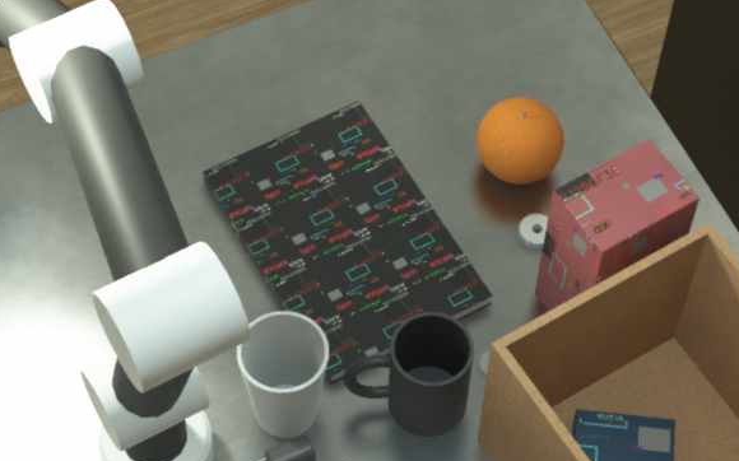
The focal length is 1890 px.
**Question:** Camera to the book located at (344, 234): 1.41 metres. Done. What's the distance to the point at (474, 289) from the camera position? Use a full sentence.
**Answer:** The depth of the point at (474, 289) is 1.39 metres.

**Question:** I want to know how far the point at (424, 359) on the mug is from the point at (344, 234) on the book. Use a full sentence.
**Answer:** From the point at (424, 359) on the mug to the point at (344, 234) on the book it is 0.12 metres.

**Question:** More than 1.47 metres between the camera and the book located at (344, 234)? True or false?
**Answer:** false

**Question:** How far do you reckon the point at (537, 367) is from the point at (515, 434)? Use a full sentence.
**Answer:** Measured point to point, the point at (537, 367) and the point at (515, 434) are 0.05 metres apart.

